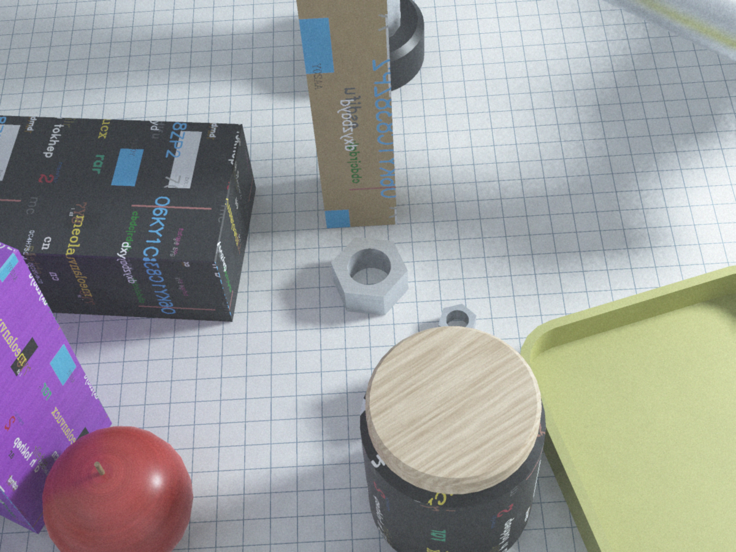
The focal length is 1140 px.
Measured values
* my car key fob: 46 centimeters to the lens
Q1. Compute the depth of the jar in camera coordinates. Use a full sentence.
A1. The z-distance from the camera to the jar is 49 centimeters.

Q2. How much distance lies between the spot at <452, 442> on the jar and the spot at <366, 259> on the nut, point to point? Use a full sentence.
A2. From the spot at <452, 442> on the jar to the spot at <366, 259> on the nut it is 19.7 centimeters.

